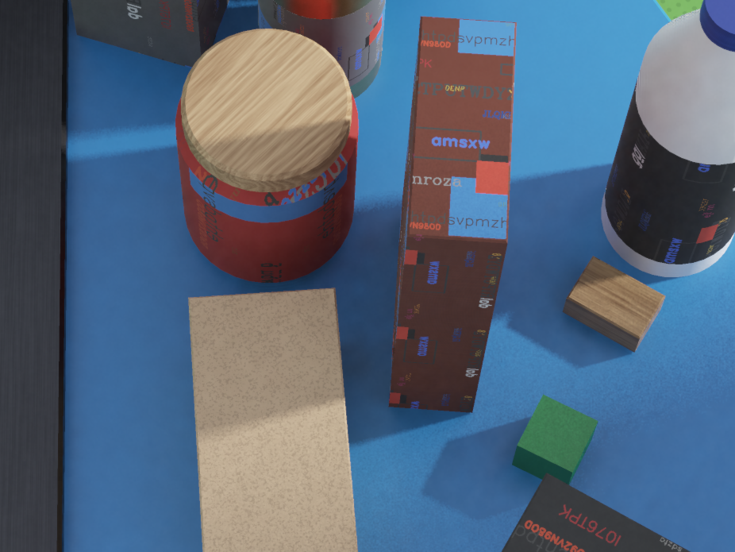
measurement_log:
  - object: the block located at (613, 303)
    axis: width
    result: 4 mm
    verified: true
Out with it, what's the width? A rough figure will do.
That 4 mm doesn't fit this picture. I'd estimate 4cm.
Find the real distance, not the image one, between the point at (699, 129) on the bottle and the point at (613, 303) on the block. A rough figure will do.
About 13cm.
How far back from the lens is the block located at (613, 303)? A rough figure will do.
About 102cm.
